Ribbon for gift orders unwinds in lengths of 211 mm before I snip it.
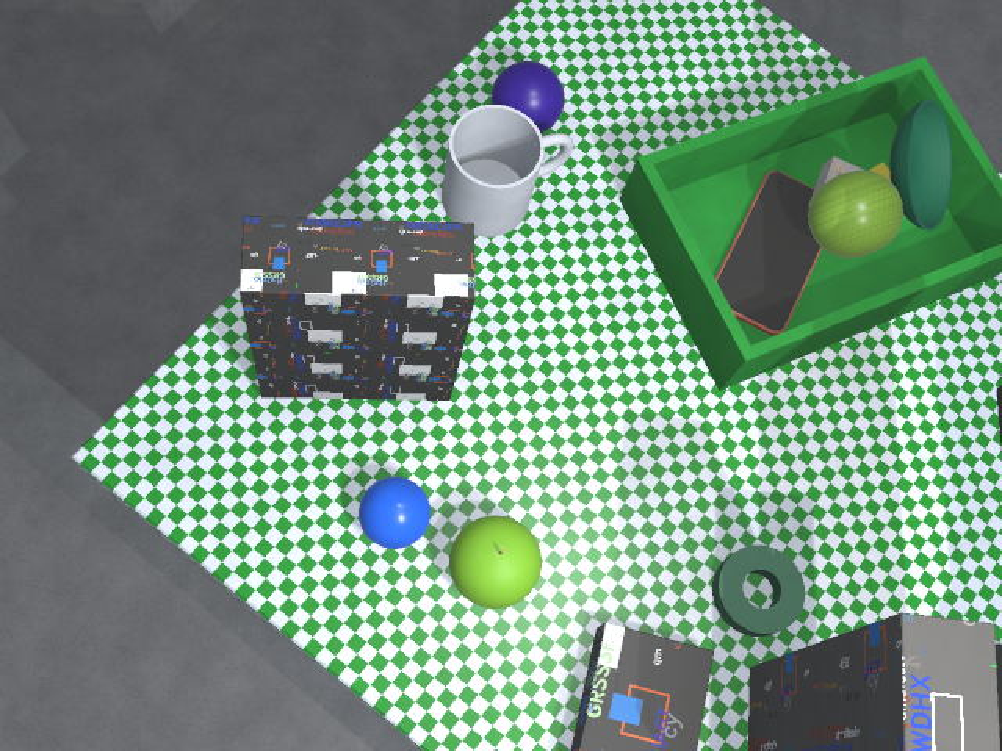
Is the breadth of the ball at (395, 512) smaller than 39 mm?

no

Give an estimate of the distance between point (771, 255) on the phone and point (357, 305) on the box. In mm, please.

Roughly 437 mm.

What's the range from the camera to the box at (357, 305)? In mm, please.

Around 823 mm.

